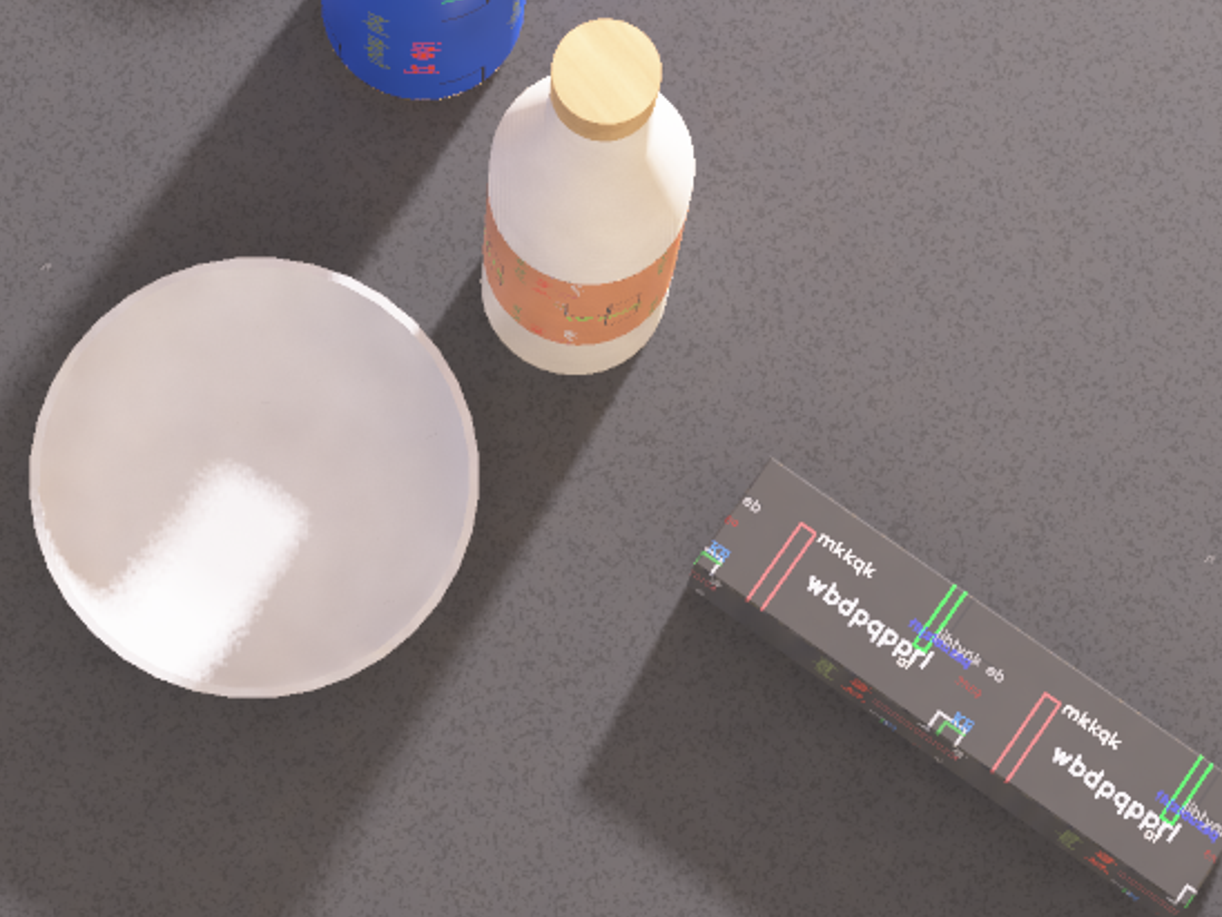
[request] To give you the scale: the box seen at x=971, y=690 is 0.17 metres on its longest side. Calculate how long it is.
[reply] Using the given value, 0.17 metres.
